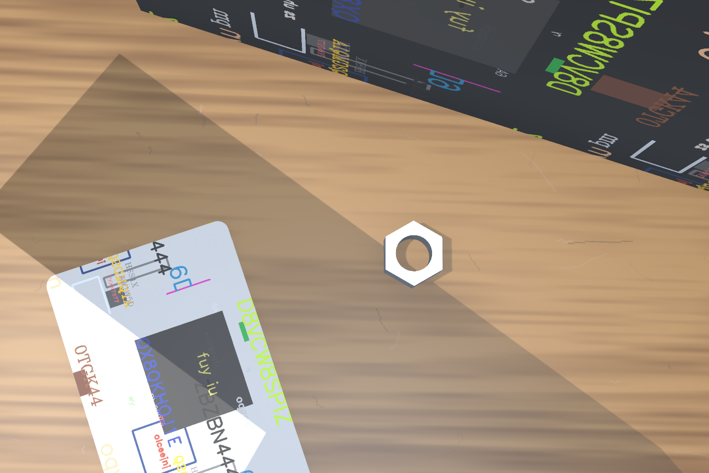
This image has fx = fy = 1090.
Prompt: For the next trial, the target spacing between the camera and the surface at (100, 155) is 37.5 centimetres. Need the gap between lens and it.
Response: 31.5 centimetres.

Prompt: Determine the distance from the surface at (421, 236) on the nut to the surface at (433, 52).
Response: 5.6 centimetres.

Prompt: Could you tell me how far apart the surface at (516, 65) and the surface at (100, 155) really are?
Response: 12.5 centimetres.

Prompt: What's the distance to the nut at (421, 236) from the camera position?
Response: 30.6 centimetres.

